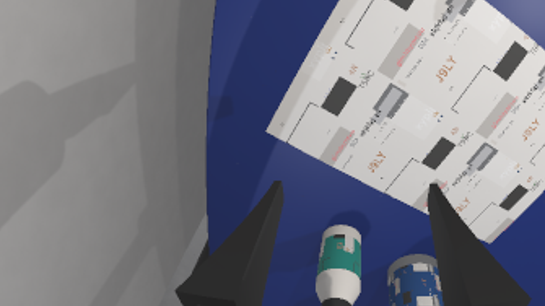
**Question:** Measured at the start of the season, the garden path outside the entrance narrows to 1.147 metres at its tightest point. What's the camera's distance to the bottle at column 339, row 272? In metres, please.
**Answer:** 0.324 metres.

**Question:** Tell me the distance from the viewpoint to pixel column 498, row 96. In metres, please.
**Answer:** 0.263 metres.

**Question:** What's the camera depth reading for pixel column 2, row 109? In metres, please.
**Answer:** 0.352 metres.

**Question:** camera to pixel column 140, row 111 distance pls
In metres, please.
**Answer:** 0.721 metres.

